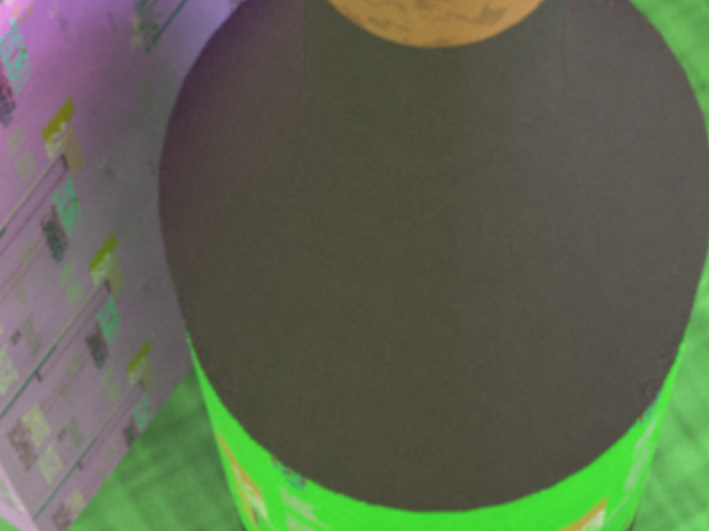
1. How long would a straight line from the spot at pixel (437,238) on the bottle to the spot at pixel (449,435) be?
~1.6 in
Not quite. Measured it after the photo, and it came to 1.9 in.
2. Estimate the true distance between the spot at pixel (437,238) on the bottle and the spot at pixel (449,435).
It's 1.9 in.
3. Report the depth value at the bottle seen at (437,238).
It's 19.4 in away.
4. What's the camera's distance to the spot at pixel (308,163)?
The camera is 19.4 in from the spot at pixel (308,163).
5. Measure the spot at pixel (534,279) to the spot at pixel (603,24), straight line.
1.6 in
